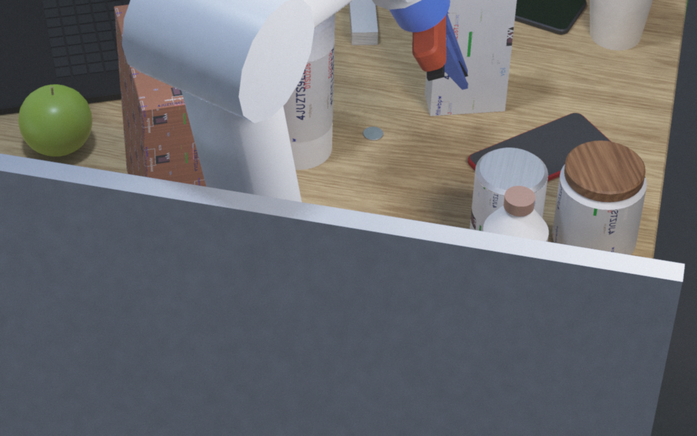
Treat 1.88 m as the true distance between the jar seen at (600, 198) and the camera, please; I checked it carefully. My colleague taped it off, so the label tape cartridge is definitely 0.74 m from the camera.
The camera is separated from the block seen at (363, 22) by 2.21 m.
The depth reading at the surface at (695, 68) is 3.63 m.
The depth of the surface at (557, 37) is 2.23 m.
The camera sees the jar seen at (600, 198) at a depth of 1.88 m.
